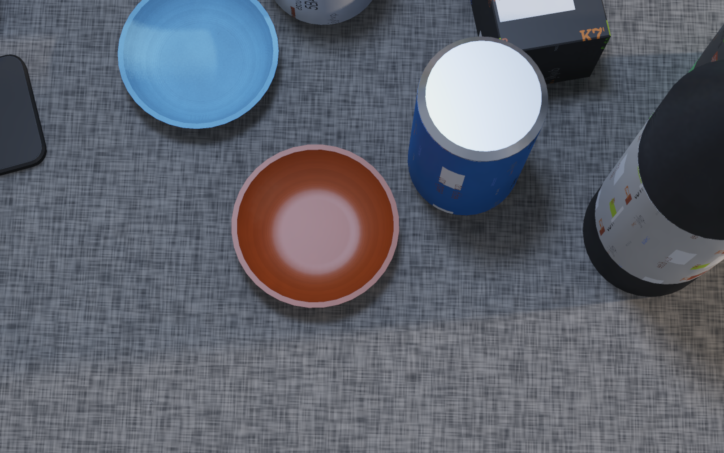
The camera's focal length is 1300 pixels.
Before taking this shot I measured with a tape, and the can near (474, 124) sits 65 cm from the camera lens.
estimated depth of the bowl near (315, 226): 75.9 cm
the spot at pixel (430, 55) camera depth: 78.8 cm
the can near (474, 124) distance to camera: 65 cm
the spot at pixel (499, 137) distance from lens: 64.9 cm
